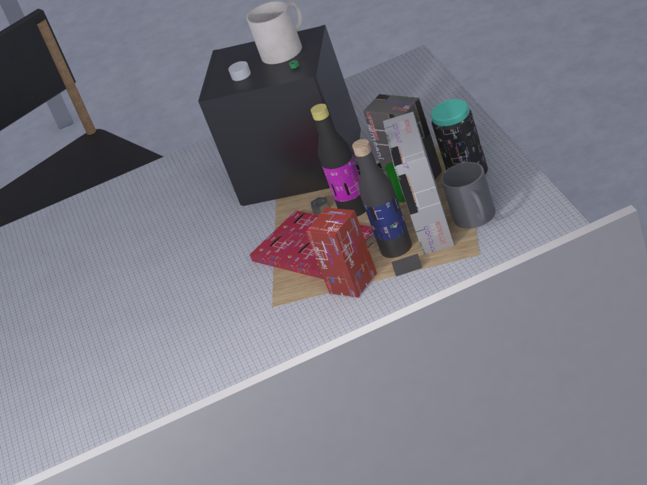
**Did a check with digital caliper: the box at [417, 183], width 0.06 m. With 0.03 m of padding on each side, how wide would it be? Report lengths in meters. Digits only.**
0.12

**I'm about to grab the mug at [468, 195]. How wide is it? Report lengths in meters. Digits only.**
0.08

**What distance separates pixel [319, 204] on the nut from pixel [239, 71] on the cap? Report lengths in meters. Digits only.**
0.3

